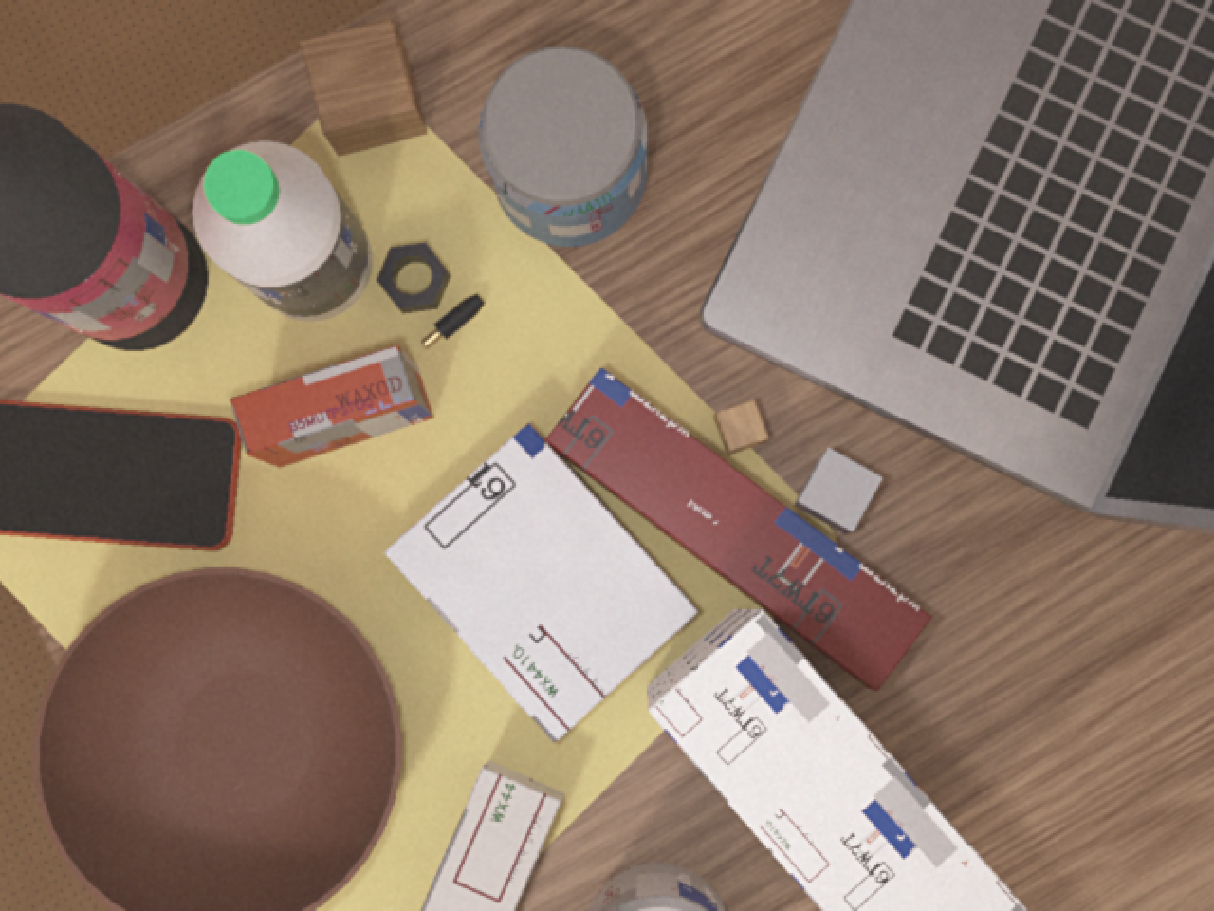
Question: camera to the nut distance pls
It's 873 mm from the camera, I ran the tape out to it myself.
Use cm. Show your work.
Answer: Depth = 87.3 cm, as given
So the depth is 87.3 cm.
